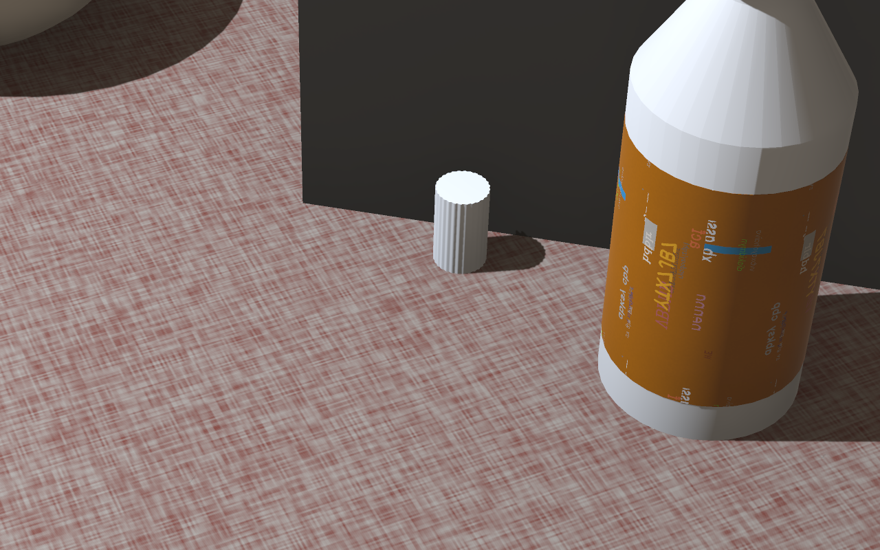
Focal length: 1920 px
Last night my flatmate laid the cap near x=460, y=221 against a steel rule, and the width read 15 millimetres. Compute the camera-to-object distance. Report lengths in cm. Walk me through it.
Real span = 1.5 cm (given)
Endpoints: (433, 221), (488, 223)
Apparent span = √((488 − 433)² + (223 − 221)²) = 55 px
Distance from the camera = focal length × real span / apparent span = 1920 × 1.5 / 55 = 52.4 cm
